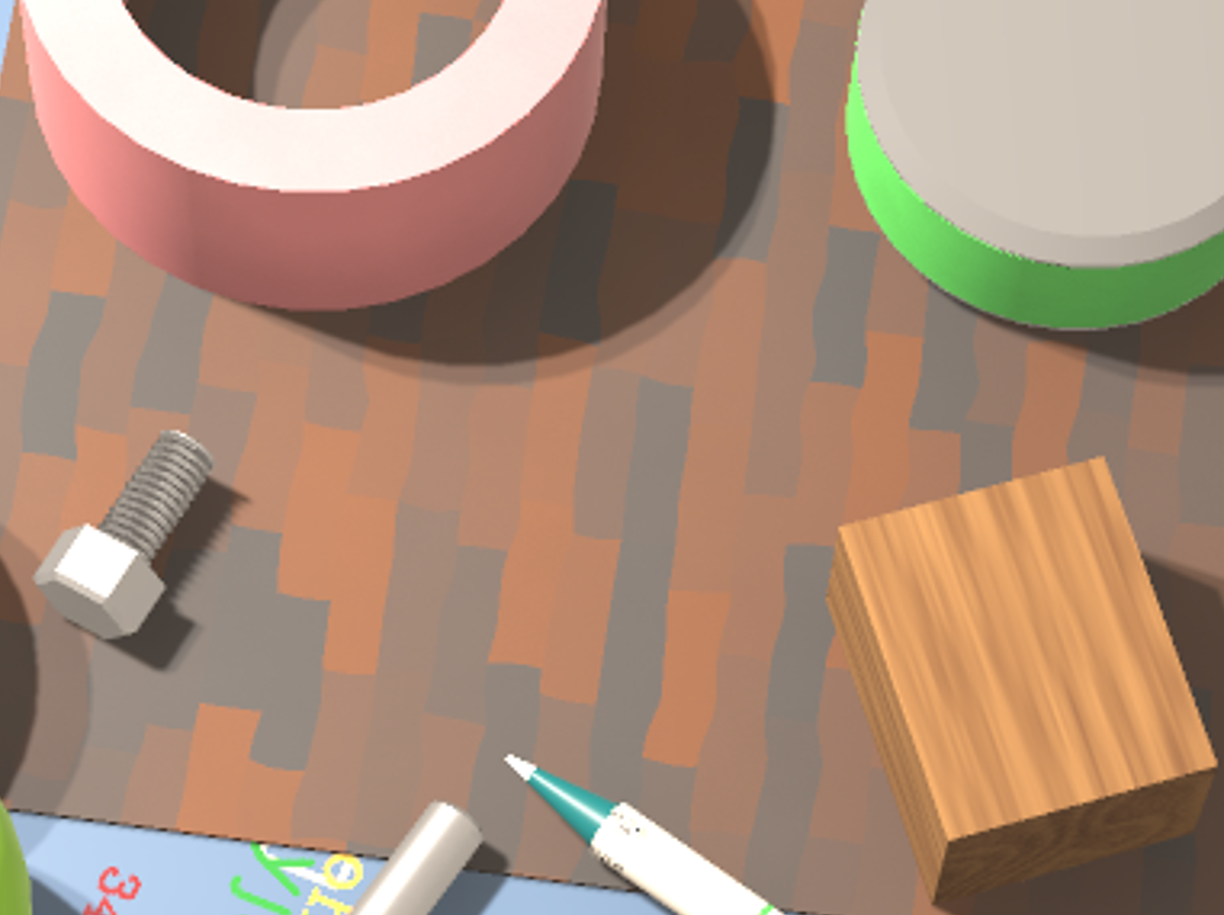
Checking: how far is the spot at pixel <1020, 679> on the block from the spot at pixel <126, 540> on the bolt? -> ~164 mm
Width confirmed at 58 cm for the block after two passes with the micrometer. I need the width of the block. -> It looks closer to 58 mm, so I'd double-check that 58 cm.
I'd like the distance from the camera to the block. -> ~979 mm
